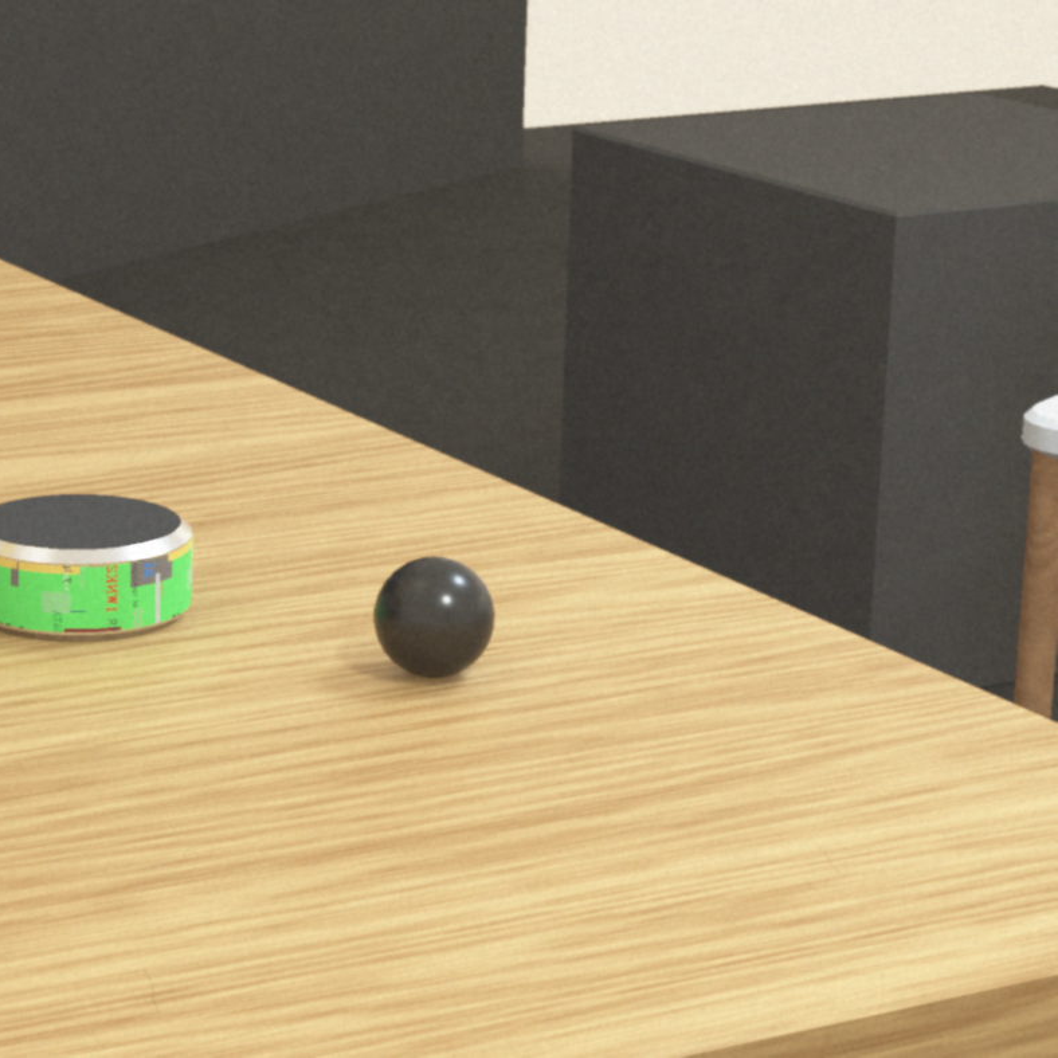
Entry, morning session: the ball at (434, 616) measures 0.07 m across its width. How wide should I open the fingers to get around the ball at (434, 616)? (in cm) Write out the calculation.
True size: about 7.0 cm, as given
There's nothing to calculate: the width is 7.0 cm.
